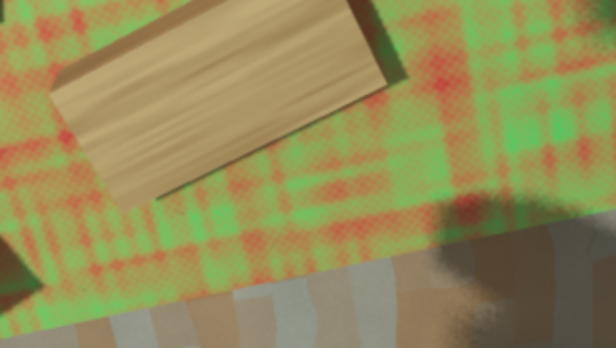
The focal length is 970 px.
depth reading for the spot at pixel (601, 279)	0.251 m.
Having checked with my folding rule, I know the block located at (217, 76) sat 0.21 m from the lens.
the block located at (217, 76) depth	0.21 m.
